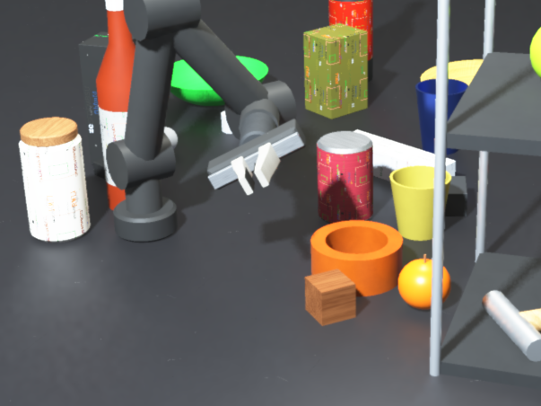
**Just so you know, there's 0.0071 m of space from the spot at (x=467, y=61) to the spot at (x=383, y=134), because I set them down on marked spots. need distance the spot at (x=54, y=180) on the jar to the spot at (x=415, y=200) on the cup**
0.47 m

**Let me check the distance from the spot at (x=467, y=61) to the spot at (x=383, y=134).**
Roughly 0.33 m. The 0.0071 m figure must have the wrong number or unit.

